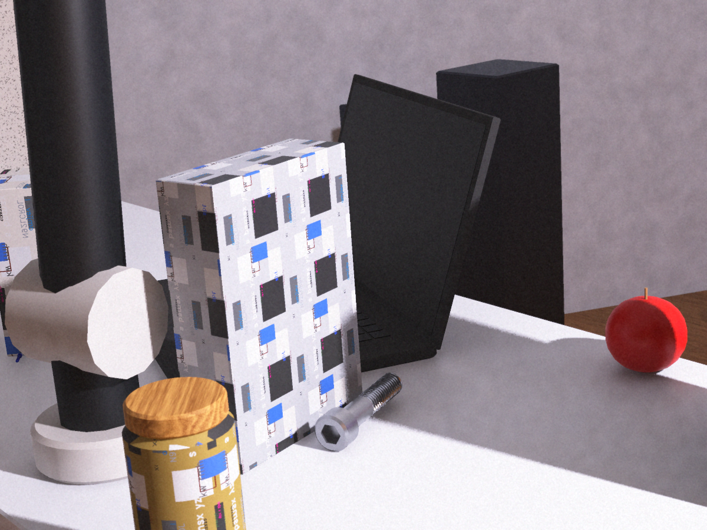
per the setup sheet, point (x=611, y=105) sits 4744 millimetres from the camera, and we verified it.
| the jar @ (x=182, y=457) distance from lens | 940 millimetres |
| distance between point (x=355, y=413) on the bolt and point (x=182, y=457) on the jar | 363 millimetres |
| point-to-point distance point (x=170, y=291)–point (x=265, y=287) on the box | 94 millimetres |
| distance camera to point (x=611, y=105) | 4744 millimetres |
